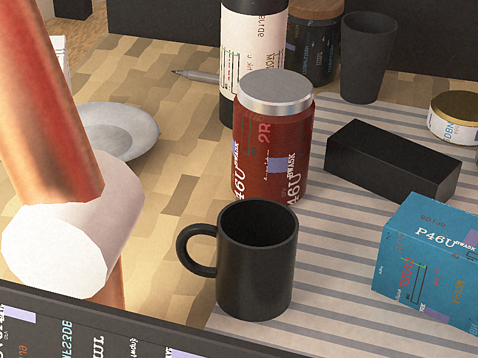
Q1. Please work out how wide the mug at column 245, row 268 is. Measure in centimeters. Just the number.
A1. 10.6

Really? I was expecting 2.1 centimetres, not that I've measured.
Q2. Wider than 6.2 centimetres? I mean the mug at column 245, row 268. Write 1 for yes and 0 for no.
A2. 1

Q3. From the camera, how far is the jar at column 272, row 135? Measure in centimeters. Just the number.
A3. 71.4

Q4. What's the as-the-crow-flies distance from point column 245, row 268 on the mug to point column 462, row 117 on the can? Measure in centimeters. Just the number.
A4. 40

